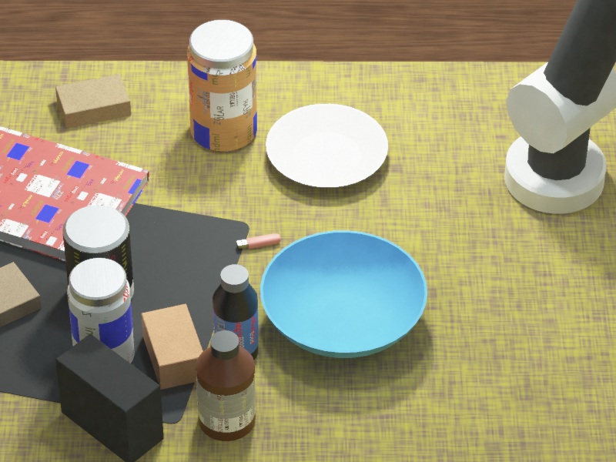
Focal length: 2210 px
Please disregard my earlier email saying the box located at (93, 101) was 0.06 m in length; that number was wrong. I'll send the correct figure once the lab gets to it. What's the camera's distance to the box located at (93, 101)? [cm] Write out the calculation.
Actual span ≈ 8.5 cm
Edges: (59, 107), (127, 94)
Span in pixels = √((127 − 59)² + (107 − 94)²) = 69 px
Distance = focal length × actual span ÷ span in pixels = 2210 × 8.5 ÷ 69 = 272.2 cm
